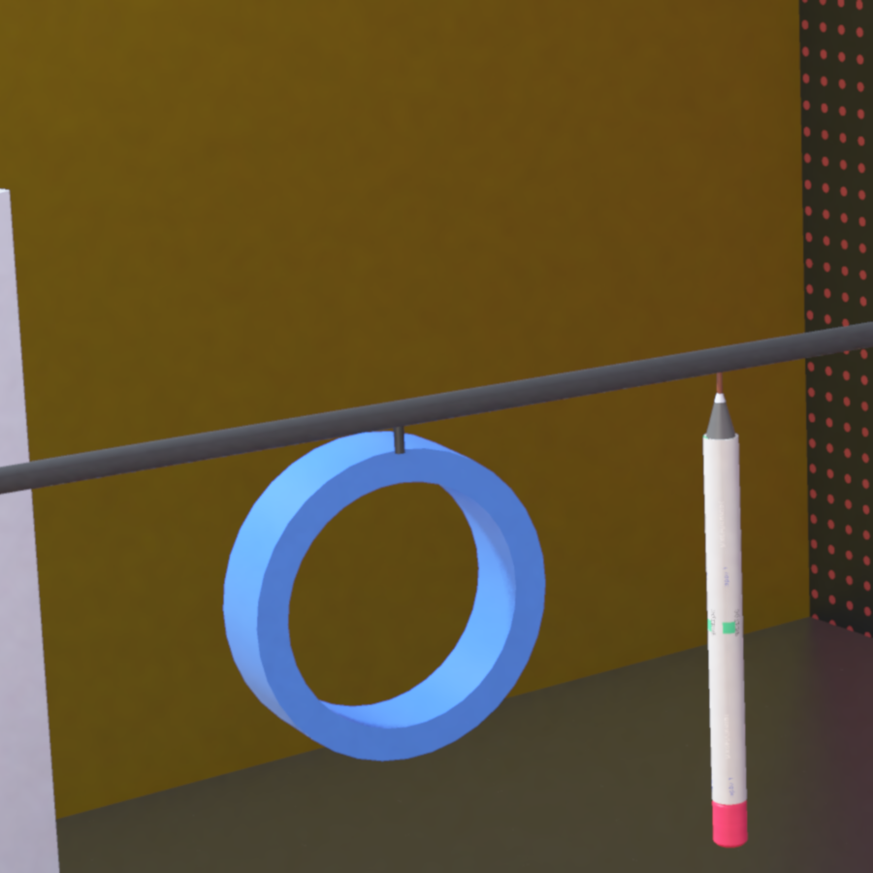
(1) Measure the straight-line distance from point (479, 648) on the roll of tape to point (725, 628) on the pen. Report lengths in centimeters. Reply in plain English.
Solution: They're about 8cm apart.
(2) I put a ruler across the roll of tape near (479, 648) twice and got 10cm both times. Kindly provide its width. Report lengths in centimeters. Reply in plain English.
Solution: 10cm wide.
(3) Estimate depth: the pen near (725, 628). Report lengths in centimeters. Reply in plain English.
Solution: 114cm.
